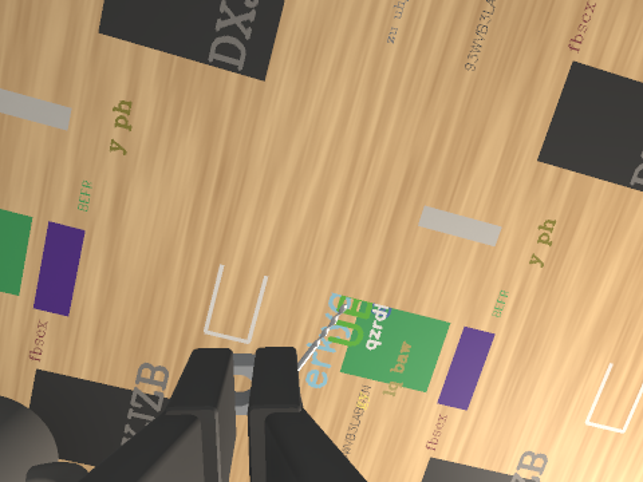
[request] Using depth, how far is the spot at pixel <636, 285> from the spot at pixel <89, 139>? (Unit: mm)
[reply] 280 mm.
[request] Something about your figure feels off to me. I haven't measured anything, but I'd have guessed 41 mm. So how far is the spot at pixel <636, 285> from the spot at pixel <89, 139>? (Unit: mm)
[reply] 280 mm.
